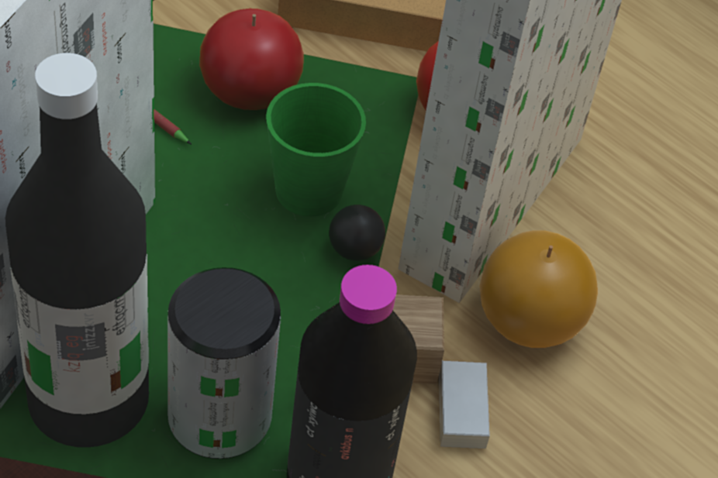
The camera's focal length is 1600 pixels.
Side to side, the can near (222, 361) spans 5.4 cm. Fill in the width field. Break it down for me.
Real size ≈ 5.4 cm (given)
Answer: 5.4 cm
